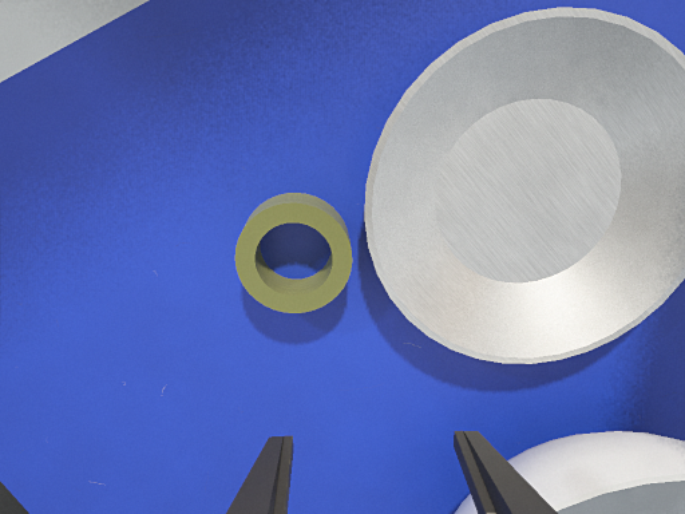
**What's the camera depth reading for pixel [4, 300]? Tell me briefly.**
The depth is 24 cm.

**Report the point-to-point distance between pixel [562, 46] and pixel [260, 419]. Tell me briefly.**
It comes to 21 cm.

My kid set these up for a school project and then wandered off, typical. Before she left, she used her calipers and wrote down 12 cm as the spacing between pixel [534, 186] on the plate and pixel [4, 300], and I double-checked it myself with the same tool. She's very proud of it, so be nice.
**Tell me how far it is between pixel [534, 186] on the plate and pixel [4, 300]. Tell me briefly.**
12 cm

